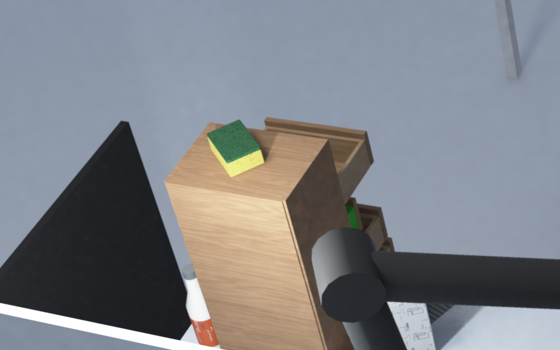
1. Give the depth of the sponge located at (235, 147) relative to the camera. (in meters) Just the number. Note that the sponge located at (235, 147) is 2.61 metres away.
2.61
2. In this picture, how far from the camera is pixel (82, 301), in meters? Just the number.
3.03
